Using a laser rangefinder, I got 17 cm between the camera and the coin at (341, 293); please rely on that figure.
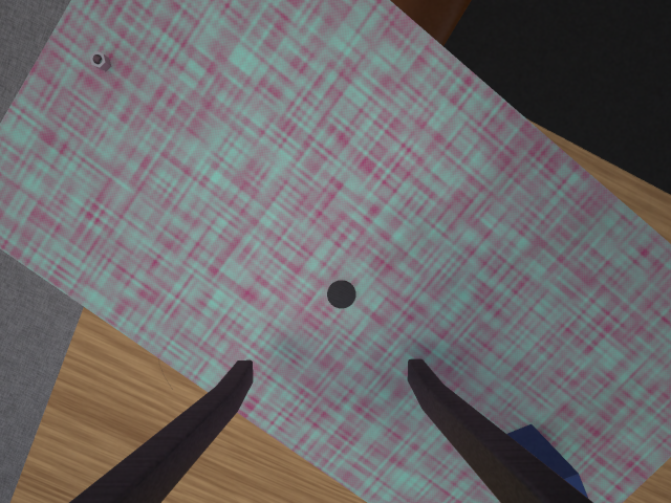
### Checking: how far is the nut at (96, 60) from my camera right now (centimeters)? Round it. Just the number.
15

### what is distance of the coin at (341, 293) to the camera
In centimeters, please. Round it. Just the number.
17

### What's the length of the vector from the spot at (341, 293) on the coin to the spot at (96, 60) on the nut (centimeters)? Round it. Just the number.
21

